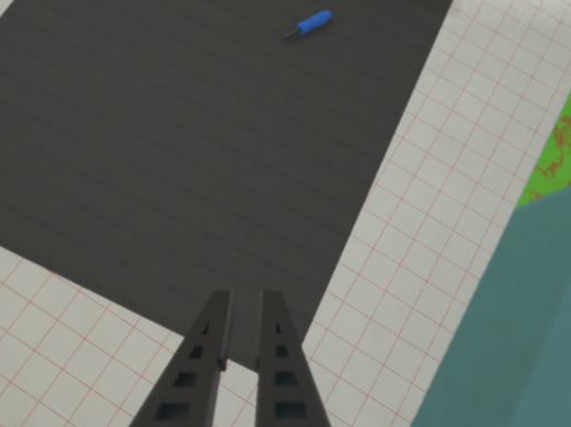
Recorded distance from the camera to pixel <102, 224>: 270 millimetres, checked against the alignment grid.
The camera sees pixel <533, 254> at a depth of 712 millimetres.
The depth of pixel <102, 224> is 270 millimetres.
